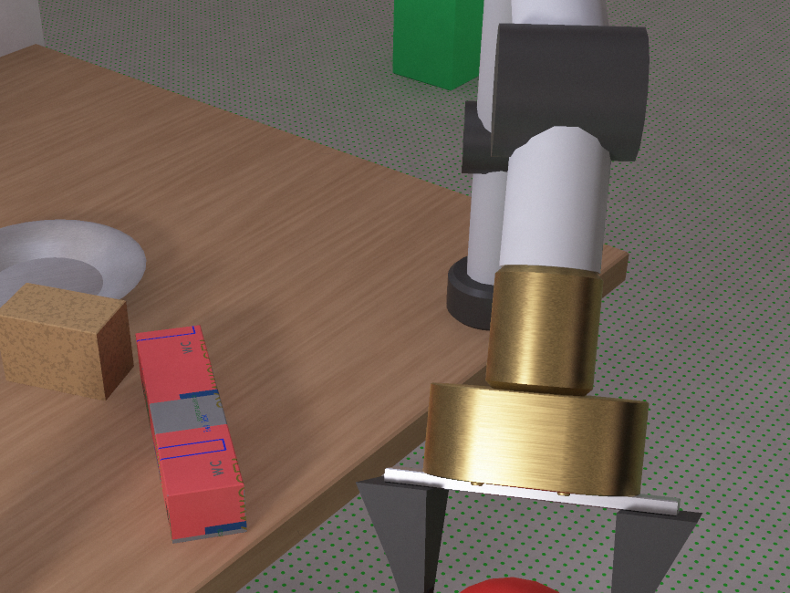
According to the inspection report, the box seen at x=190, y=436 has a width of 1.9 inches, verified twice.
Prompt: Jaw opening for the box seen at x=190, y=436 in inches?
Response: 1.9 inches

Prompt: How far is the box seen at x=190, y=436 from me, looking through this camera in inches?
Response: about 32 inches

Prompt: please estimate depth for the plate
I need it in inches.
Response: about 41.7 inches

